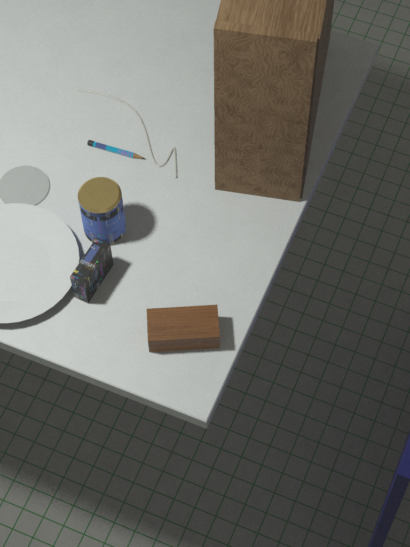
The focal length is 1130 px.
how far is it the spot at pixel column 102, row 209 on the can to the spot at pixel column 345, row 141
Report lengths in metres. 1.41 metres.
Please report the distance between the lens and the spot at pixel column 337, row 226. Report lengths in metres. 3.01 metres.
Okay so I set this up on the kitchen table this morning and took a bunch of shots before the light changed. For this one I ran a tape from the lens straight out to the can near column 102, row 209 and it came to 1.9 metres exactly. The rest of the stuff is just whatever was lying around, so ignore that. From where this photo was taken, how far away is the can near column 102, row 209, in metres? 1.9 metres.
